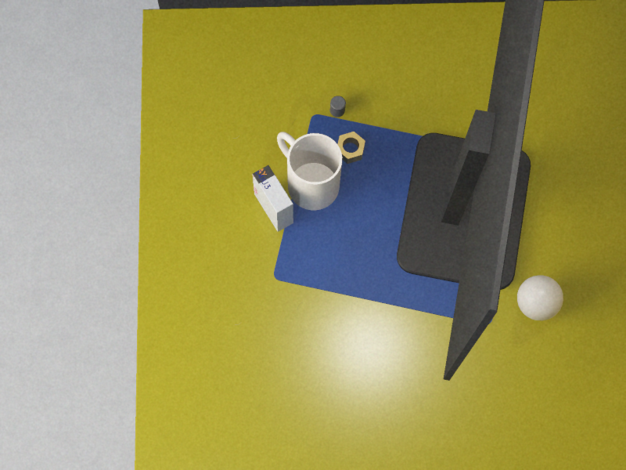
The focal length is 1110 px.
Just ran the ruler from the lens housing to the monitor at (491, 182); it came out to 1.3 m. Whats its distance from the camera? According to the information above, 1.3 m.
